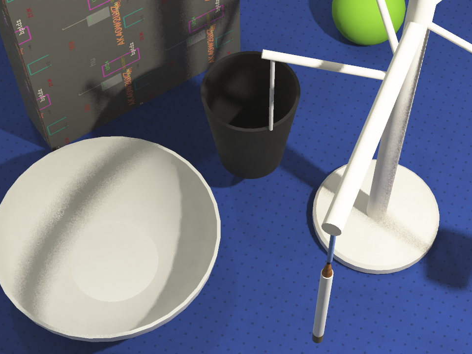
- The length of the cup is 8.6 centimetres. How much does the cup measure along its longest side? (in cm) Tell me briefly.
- According to the information above, 8.6 centimetres.
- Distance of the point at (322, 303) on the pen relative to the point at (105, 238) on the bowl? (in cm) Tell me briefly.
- 22.7 centimetres
